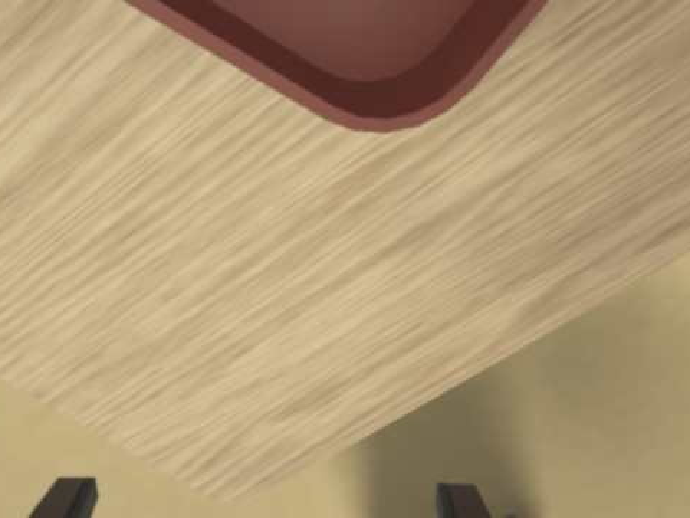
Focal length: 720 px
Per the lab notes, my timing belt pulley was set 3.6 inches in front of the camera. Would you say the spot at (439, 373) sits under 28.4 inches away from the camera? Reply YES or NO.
YES

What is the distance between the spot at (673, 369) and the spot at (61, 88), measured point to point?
Close to 71.7 inches.

